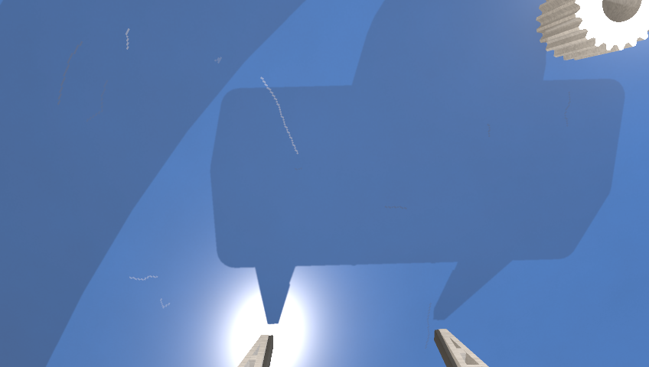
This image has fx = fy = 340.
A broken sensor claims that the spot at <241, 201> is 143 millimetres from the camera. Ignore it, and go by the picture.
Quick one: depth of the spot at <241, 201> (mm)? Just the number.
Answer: 151
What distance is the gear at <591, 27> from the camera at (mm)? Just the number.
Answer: 118
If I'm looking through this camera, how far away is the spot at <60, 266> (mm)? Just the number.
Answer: 156
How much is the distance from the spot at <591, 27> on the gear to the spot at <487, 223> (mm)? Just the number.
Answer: 82
